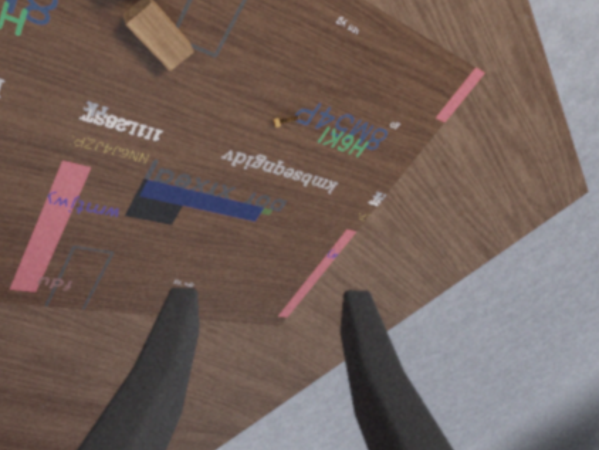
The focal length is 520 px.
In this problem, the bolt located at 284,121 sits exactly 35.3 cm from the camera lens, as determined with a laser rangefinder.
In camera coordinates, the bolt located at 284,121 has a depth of 35.3 cm.
